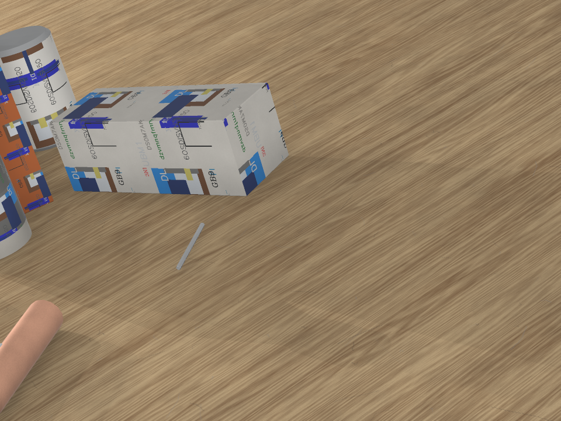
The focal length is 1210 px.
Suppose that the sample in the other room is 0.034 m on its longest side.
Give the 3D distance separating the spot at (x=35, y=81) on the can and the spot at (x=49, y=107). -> about 0.03 m
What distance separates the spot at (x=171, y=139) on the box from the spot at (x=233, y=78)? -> about 0.268 m
